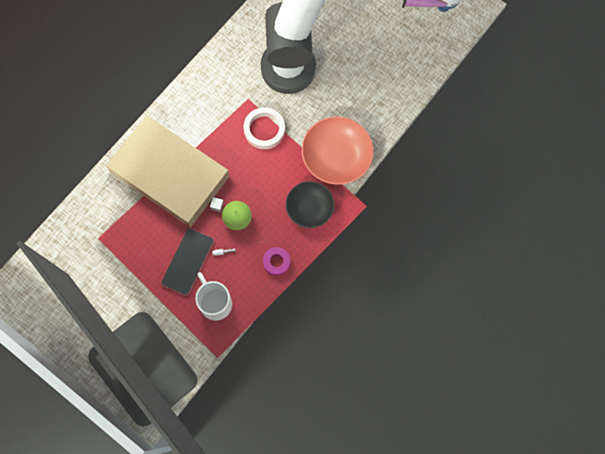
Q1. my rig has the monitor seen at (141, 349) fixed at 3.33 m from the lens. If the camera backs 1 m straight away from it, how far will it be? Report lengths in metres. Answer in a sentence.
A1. That comes to 4.33 m.

